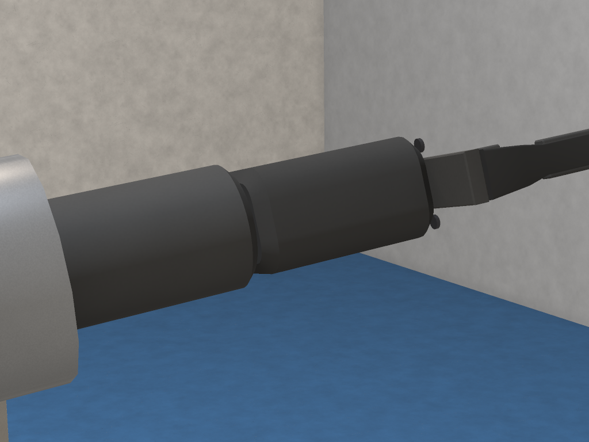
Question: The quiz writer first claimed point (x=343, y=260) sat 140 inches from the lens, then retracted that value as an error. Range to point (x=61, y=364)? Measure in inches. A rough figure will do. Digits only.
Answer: 14

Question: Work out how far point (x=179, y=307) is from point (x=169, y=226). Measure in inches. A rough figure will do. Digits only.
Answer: 142

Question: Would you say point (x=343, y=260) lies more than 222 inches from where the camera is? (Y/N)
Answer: N

